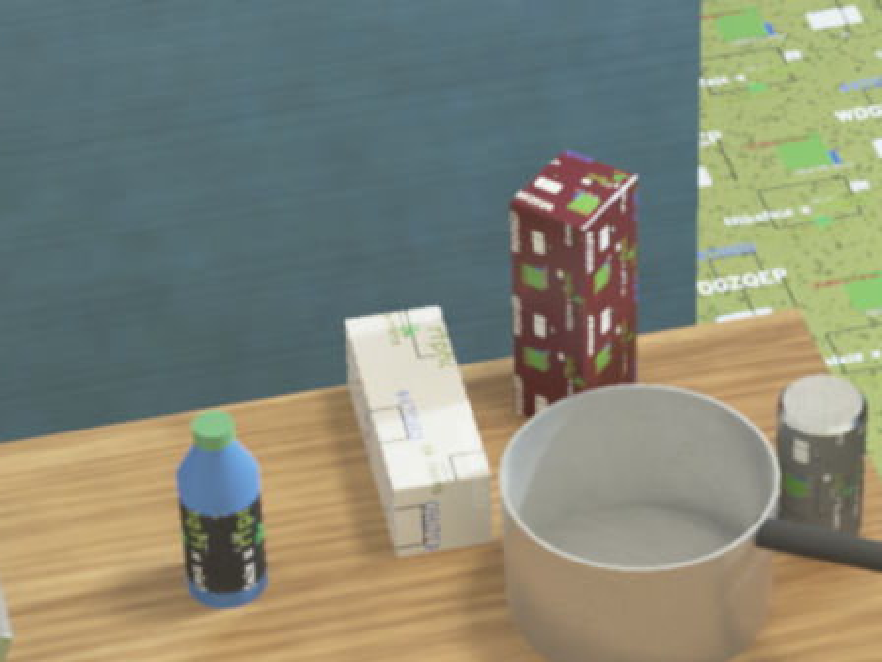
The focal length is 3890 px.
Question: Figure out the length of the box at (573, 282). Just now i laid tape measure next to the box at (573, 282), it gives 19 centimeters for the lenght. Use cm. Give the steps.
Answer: True size ≈ 19.0 cm (from the question)
Answer: 19.0 cm
